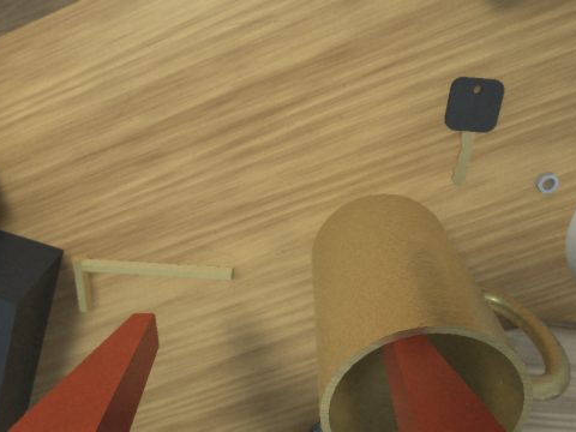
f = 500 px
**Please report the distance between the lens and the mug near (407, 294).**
17 cm

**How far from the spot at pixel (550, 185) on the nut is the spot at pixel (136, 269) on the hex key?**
22 cm

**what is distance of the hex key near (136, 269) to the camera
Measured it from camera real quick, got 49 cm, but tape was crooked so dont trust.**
27 cm

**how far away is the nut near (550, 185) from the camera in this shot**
25 cm

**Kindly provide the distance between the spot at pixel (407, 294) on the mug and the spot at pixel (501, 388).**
6 cm

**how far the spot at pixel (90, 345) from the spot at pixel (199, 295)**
7 cm

